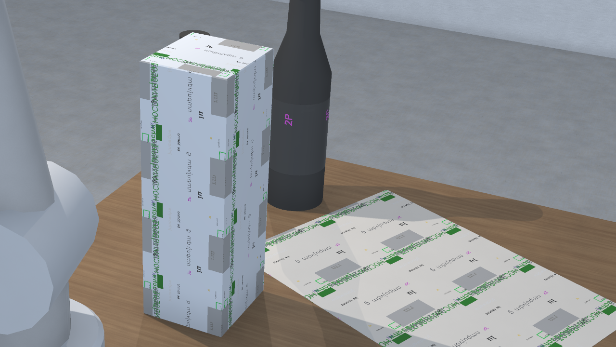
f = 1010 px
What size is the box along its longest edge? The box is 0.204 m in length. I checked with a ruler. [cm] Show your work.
Physical size: about 20.4 cm (as stated)
Answer: 20.4 cm
